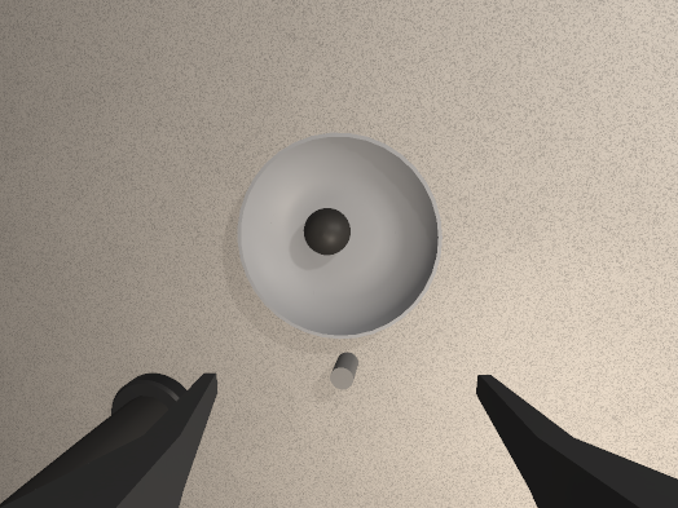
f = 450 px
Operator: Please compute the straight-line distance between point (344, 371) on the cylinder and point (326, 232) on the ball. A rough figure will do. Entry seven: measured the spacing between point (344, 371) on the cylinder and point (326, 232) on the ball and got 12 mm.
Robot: Roughly 12cm. The 12 mm figure must have the wrong number or unit.
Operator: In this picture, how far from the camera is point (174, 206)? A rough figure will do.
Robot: 42cm
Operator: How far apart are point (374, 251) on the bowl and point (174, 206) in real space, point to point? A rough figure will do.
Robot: 20cm
